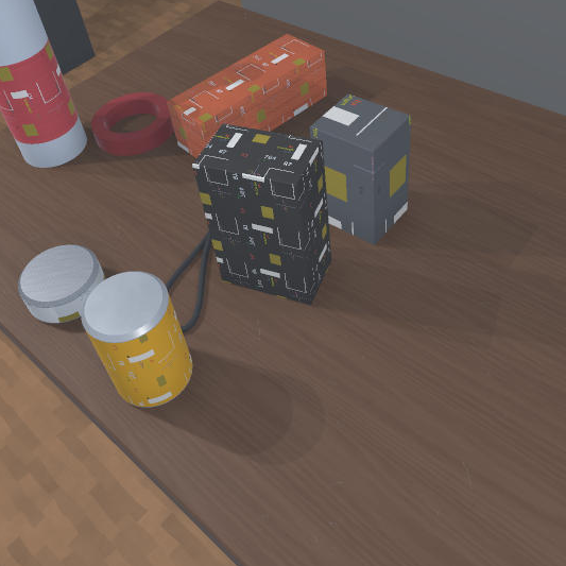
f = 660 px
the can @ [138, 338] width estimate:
7 cm
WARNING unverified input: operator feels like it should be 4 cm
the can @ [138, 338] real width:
7 cm
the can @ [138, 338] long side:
12.5 cm
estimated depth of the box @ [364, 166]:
63.1 cm
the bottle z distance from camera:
74.9 cm
